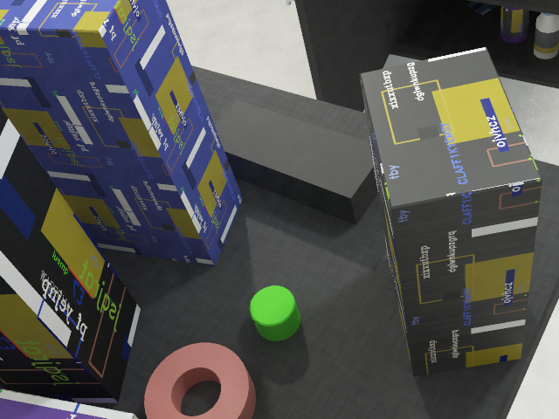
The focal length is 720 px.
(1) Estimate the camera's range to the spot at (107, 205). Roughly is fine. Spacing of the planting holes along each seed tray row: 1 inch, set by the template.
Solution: 20 inches
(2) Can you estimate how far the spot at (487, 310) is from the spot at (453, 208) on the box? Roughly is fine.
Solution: 4 inches
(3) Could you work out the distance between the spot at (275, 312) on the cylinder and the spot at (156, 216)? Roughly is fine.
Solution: 4 inches
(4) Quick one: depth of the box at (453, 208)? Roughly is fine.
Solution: 12 inches
